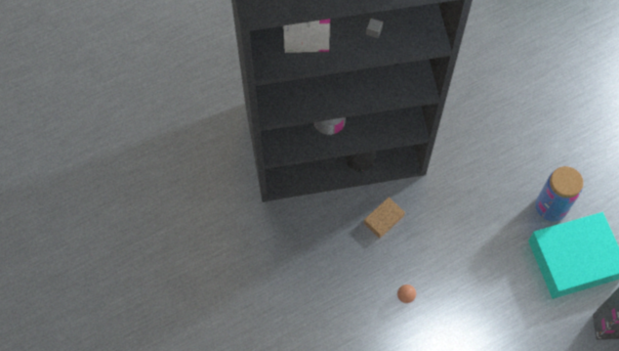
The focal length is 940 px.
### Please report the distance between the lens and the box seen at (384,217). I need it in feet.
Maybe 6.6 feet.

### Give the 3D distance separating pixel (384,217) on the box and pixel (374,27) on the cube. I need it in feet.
About 1.7 feet, straight-line.

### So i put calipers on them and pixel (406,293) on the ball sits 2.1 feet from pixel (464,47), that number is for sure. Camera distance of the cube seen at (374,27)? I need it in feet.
The depth is 5.2 feet.

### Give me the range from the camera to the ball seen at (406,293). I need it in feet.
6.3 feet from the camera.

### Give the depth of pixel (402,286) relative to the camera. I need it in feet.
The camera is 6.3 feet from pixel (402,286).

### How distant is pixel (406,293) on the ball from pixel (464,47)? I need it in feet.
Straight line: 2.1 feet.

